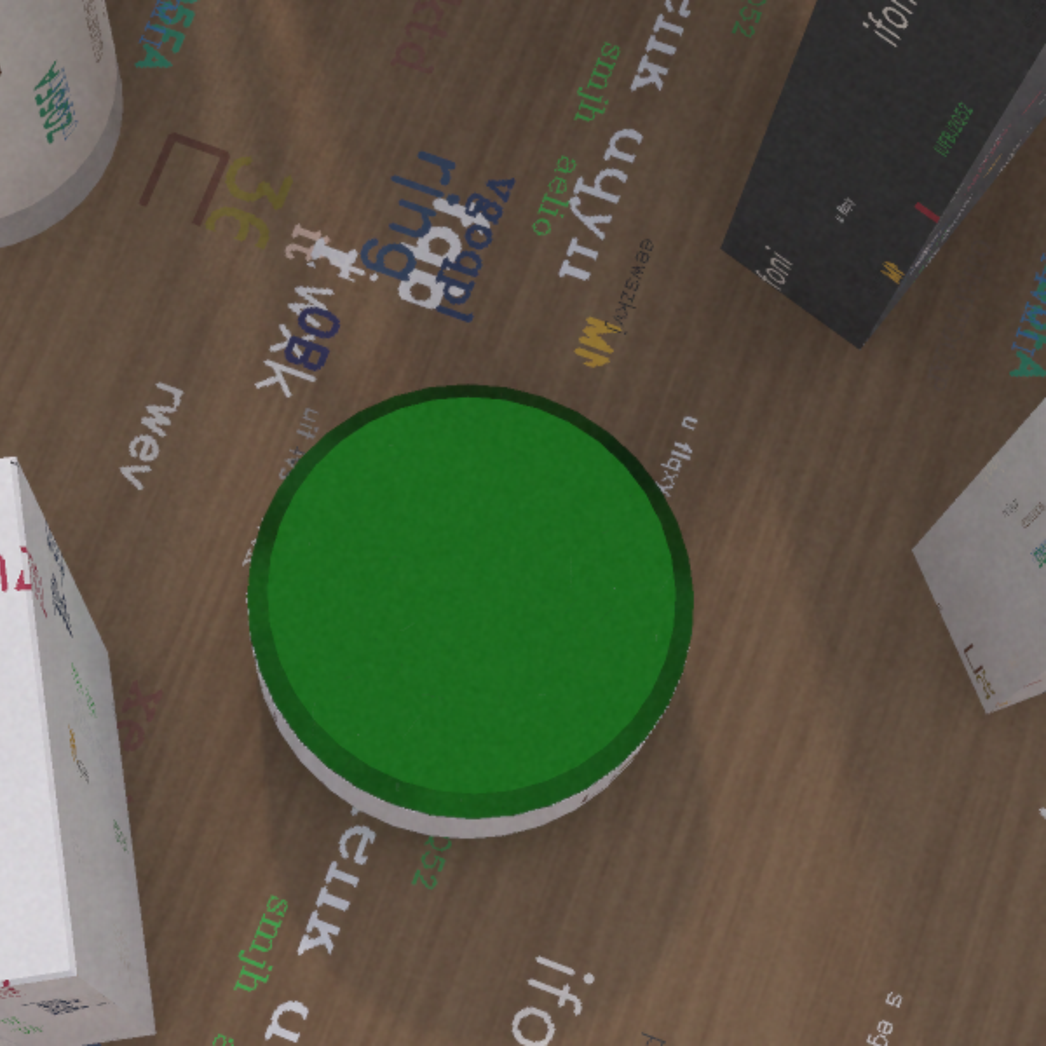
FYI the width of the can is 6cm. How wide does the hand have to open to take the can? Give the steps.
True span: about 6.0 cm (from the question)
No estimate is needed, so the answer is 6.0 cm.
